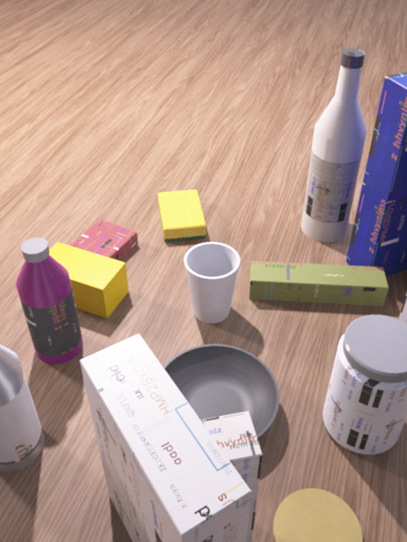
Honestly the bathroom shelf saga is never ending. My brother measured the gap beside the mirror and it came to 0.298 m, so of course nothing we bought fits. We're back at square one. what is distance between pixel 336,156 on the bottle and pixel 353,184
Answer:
Roughly 0.066 m.
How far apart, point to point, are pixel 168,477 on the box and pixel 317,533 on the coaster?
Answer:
Roughly 0.266 m.
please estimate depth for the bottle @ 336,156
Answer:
Roughly 0.82 m.
